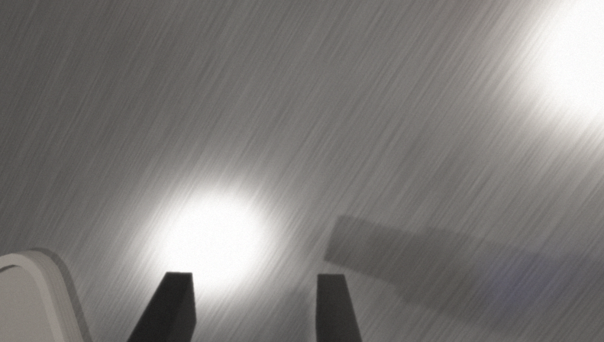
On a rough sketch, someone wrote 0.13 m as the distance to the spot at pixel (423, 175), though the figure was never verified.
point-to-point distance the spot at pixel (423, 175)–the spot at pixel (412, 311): 0.05 m
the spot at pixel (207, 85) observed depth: 0.19 m
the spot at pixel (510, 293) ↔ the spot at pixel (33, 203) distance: 0.23 m
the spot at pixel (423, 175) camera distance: 0.17 m
